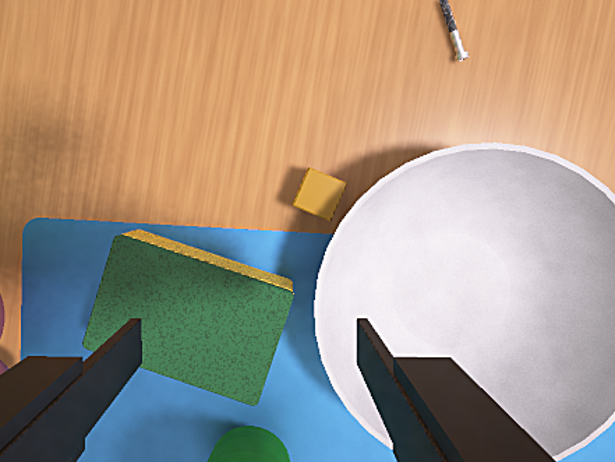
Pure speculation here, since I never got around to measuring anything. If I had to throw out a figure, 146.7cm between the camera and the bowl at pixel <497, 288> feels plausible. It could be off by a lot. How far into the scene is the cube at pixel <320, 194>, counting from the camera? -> Close to 24.1cm.
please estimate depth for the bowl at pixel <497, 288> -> About 27.2cm.
